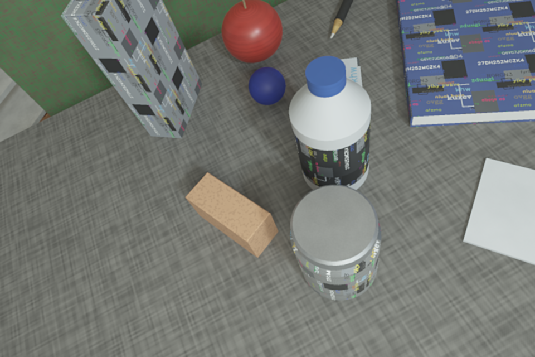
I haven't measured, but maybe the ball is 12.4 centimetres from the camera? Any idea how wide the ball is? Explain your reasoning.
Depth ≈ 45.2 cm
Opposite edges: (248, 85), (285, 85)
Apparent size = 285 - 248 = 37 px
Focal length ≈ 410 px
True size = depth * apparent size / focal length = 45.2 * 37 / 410 = 4.1 cm
